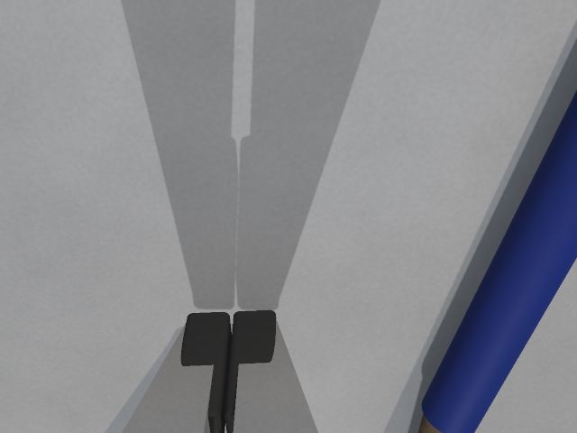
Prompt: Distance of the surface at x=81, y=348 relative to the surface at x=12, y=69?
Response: About 6 centimeters

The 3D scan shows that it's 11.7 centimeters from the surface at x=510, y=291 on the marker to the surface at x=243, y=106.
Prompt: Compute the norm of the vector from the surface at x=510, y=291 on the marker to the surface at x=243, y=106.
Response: 11.7 centimeters

